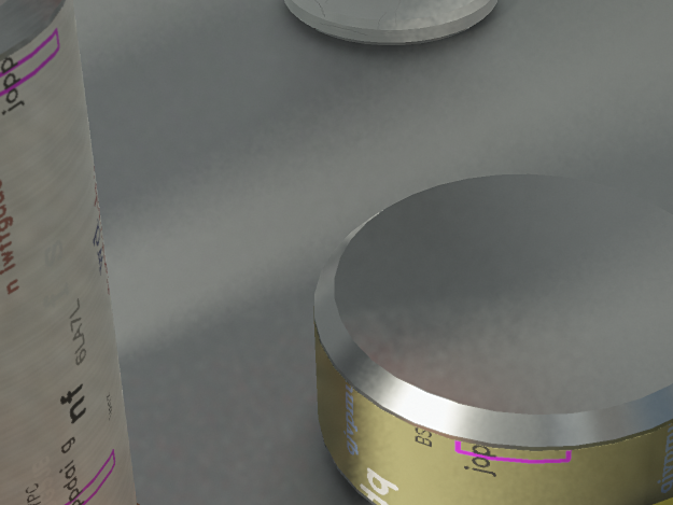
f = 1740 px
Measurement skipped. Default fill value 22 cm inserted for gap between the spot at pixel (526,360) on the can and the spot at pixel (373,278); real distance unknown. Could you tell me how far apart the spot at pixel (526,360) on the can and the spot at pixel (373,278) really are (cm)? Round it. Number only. 4
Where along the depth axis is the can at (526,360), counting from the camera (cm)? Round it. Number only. 32
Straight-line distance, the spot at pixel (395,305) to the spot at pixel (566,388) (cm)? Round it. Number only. 4
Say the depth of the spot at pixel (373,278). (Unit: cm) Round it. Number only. 34
